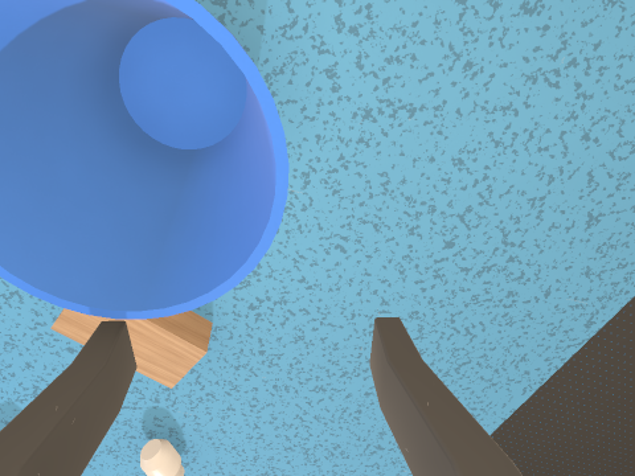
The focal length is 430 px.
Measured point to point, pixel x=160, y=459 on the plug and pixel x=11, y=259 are 23cm apart.
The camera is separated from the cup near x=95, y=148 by 16cm.
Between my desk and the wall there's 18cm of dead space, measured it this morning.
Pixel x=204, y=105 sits 19cm from the camera.
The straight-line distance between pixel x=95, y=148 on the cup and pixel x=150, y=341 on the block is 11cm.
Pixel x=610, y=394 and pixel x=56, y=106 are 177cm apart.
